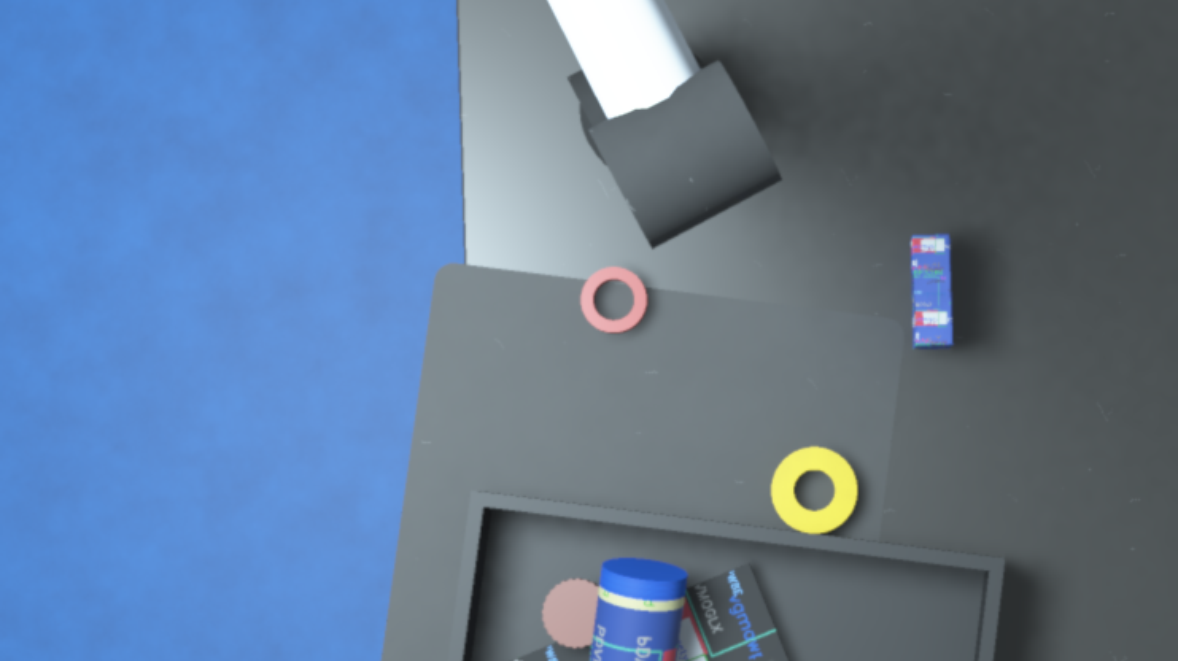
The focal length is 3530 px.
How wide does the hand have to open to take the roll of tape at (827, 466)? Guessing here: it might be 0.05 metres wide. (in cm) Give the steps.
Distance from the camera ≈ 268.3 cm
Edge pixels: (771, 490), (856, 490)
Span in the image = 856 - 771 = 85 px
Physical span = distance from the camera * span in the image / focal length = 268.3 * 85 / 3530 = 6.5 cm
